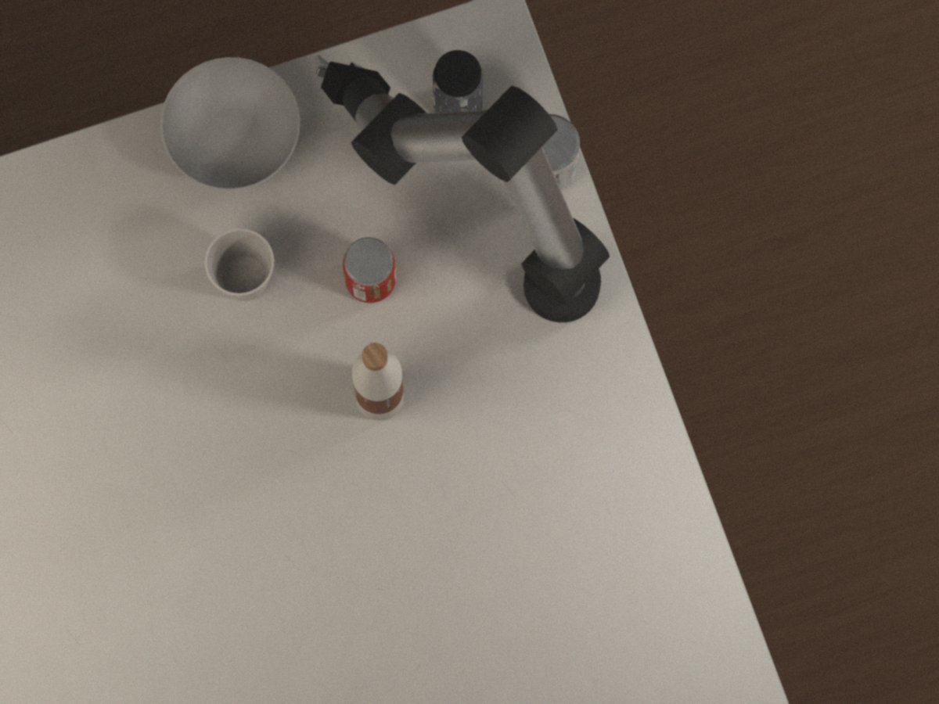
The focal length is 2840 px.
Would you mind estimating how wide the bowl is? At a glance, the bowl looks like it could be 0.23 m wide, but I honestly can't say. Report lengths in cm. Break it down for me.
Depth ≈ 358.7 cm
Edge pixels: (160, 123), (299, 123)
Size in the image = 299 - 160 = 139 px
True size = depth × size in the image / focal length = 358.7 × 139 / 2840 = 17.6 cm
